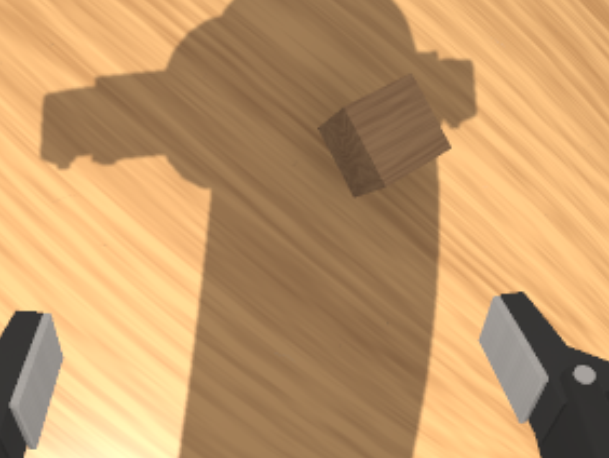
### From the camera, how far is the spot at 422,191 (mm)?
219 mm

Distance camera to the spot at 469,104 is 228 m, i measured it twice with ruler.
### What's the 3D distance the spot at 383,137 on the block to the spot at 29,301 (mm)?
137 mm

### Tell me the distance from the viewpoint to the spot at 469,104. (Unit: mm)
Roughly 228 mm. The 228 m figure must have the wrong number or unit.

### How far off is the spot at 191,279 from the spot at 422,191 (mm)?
98 mm

